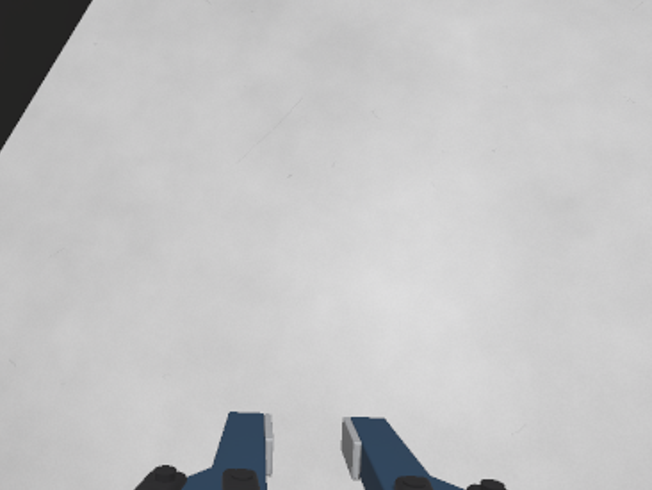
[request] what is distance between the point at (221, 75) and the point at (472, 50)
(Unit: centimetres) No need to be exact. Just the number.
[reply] 11
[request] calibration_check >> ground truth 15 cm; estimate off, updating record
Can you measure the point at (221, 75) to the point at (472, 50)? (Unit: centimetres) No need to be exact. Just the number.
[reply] 15
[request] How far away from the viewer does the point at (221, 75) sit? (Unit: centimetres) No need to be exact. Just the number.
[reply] 37
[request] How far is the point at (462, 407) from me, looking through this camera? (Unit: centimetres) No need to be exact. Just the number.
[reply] 30
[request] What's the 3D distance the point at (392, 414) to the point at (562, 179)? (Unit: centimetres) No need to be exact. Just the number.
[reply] 16
